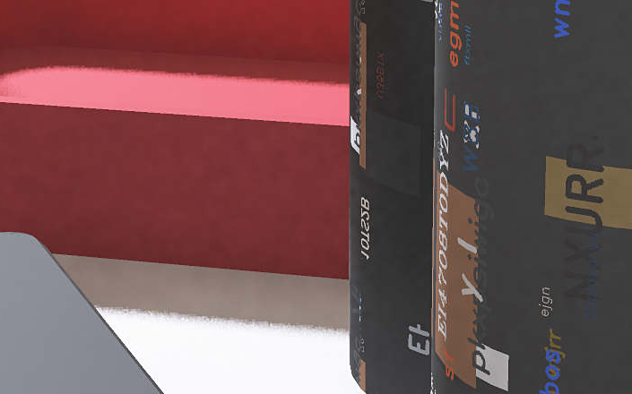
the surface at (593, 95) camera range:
11 inches
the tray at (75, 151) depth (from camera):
19.6 inches
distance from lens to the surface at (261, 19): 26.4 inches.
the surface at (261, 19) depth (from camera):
26.4 inches
